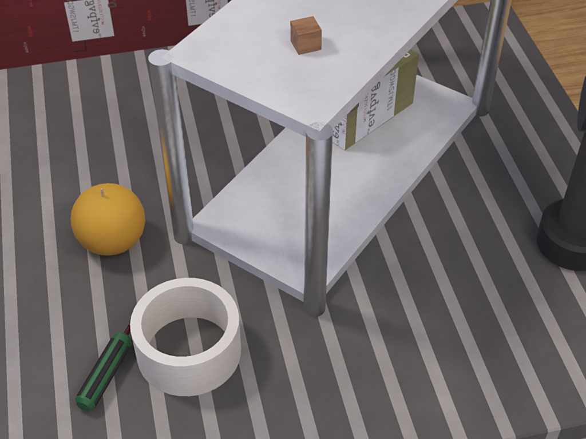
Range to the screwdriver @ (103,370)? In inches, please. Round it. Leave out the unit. 33
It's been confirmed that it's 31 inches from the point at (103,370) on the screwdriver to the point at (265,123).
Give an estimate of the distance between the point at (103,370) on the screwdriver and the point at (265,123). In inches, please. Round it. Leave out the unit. 31
